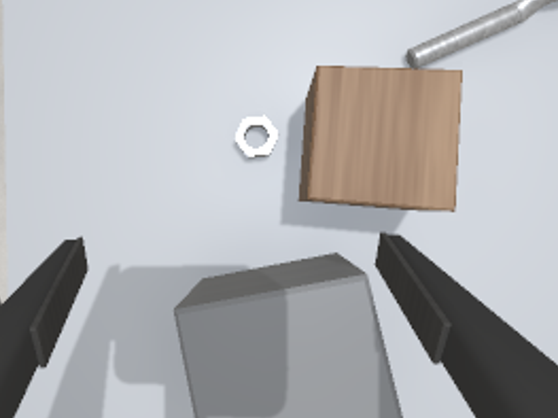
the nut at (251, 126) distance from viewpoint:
17.7cm
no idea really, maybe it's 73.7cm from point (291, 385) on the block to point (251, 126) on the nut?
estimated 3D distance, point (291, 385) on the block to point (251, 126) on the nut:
10.1cm
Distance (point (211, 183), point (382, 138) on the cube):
7.7cm
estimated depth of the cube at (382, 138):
13.9cm
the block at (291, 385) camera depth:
12.6cm
